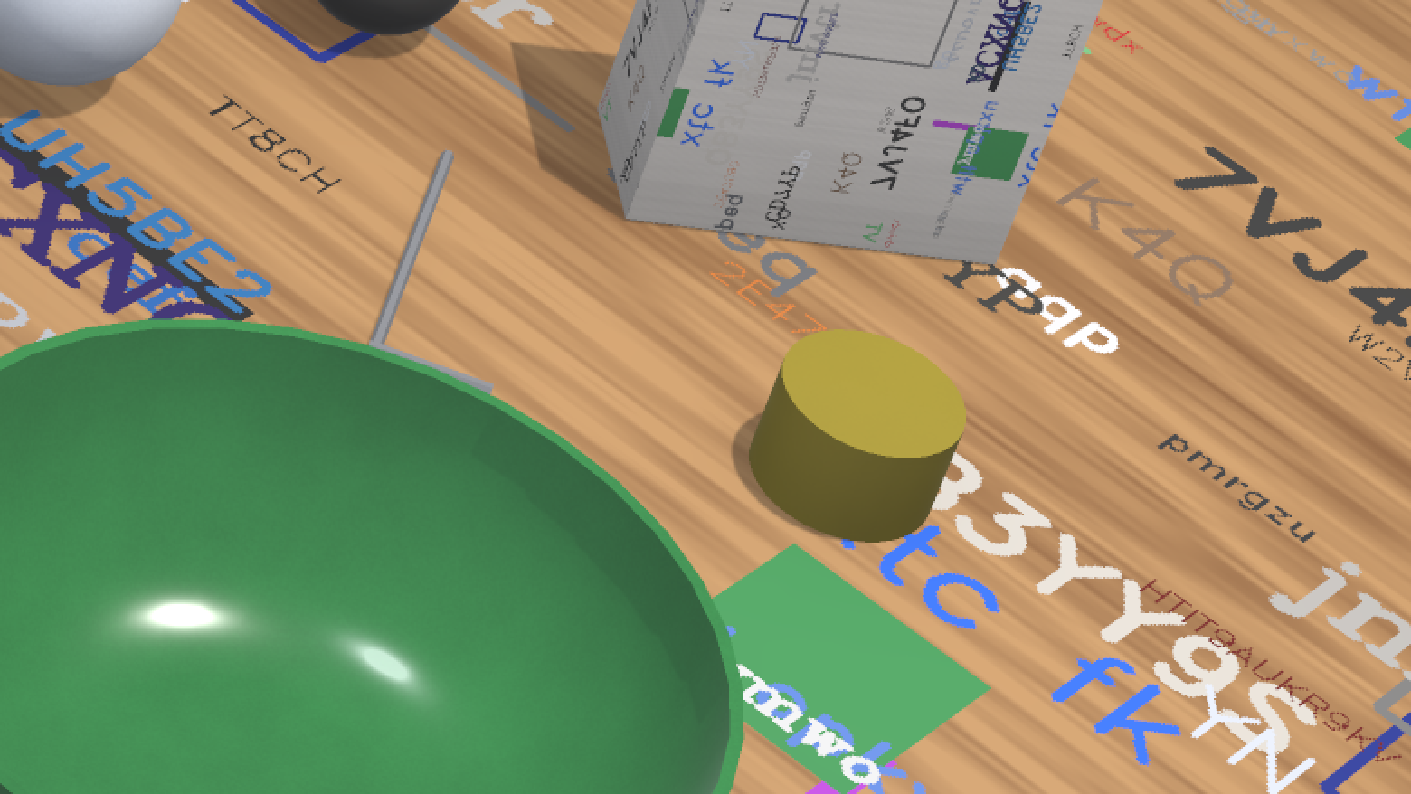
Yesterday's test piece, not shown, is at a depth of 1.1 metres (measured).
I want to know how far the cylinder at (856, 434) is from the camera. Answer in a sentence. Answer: The z-distance from the camera to the cylinder at (856, 434) is 1.58 metres.
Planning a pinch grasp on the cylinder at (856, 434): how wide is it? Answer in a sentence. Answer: For the cylinder at (856, 434), the width is 0.04 metres.
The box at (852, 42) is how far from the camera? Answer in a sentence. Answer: The range from the camera to the box at (852, 42) is 1.64 metres.
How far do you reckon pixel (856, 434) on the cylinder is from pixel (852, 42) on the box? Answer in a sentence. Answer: From pixel (856, 434) on the cylinder to pixel (852, 42) on the box it is 0.11 metres.
